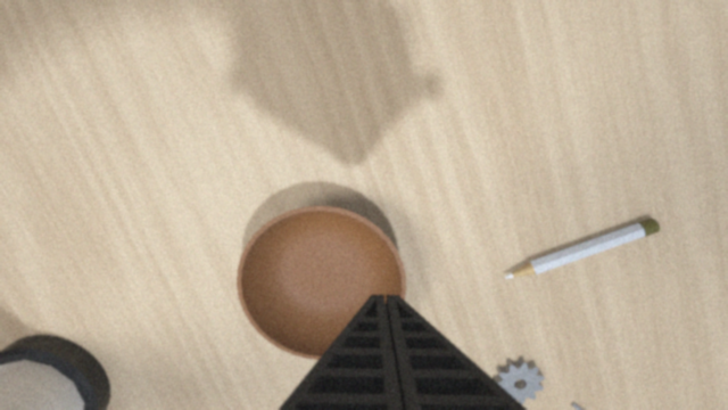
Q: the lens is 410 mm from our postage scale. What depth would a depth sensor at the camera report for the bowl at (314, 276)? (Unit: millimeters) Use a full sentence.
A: Along the camera's viewing axis, the bowl at (314, 276) is 293 mm out.
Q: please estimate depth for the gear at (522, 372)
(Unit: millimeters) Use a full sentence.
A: Seen from the camera, the gear at (522, 372) lies at a depth of 310 mm.
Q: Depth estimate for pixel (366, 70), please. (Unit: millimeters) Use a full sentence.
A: The z-distance from the camera to pixel (366, 70) is 258 mm.
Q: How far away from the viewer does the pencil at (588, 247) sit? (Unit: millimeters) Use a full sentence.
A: The pencil at (588, 247) has a depth from the camera of 280 mm.
